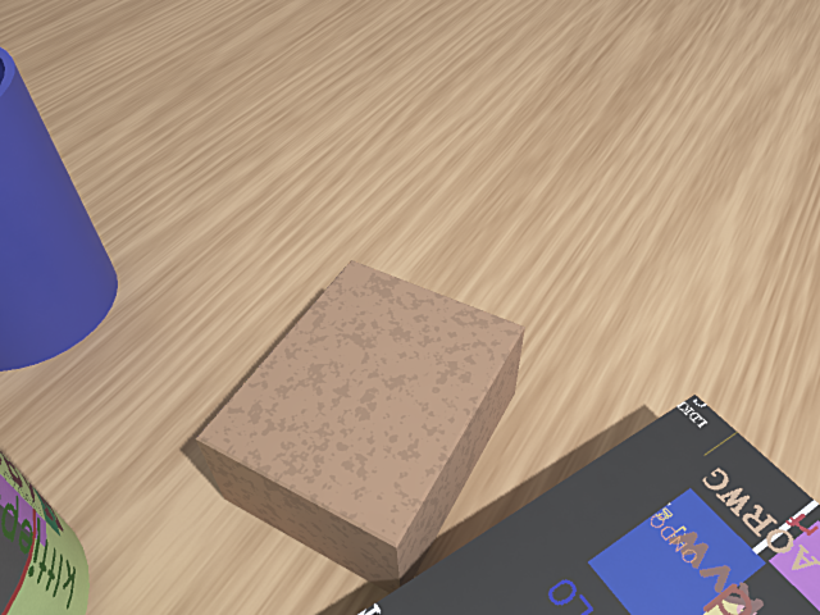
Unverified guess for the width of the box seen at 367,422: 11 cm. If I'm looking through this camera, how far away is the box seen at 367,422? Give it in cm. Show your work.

Real span ≈ 7.3 cm
Opposite edges: (268, 355), (472, 468)
Span in pixels = sqrt((472 - 268)^2 + (468 - 355)^2) = 233 px
Focal length ≈ 680 px
Depth = focal length * real span / span in pixels = 680 * 7.3 / 233 = 21.3 cm
